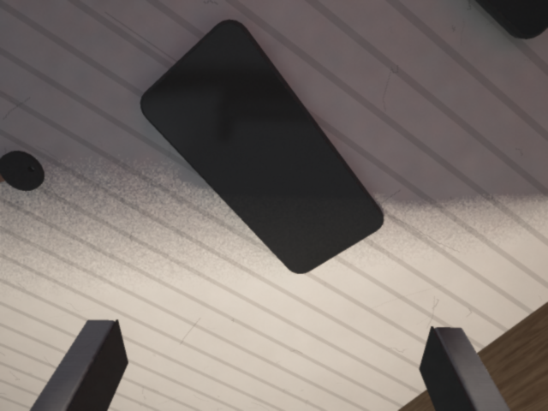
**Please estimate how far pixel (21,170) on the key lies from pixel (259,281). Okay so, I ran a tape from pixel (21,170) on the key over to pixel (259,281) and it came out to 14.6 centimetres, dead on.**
According to the information above, 14.6 centimetres.

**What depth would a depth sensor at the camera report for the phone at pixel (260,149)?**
18.3 centimetres.

